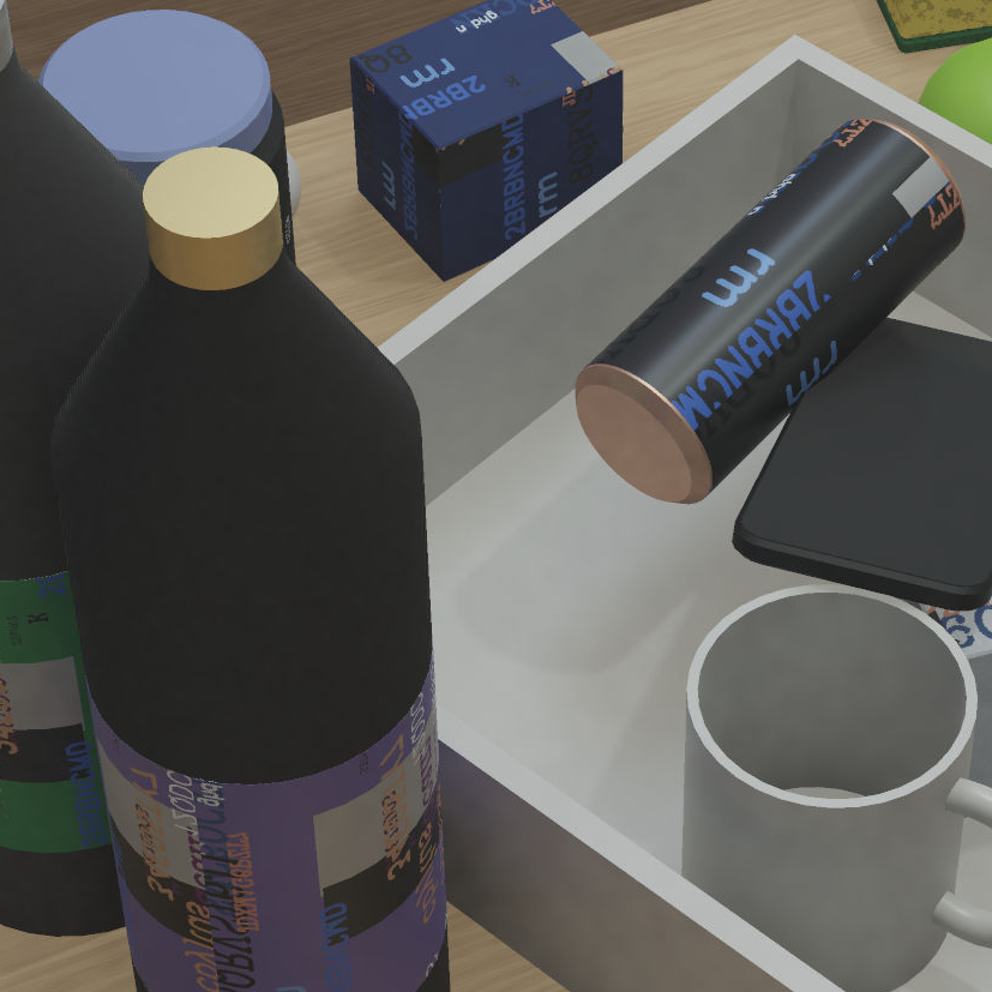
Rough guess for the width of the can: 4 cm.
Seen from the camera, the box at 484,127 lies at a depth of 119 cm.
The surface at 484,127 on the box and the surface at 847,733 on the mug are 26 cm apart.
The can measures 5 cm across.
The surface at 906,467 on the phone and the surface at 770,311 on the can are 6 cm apart.
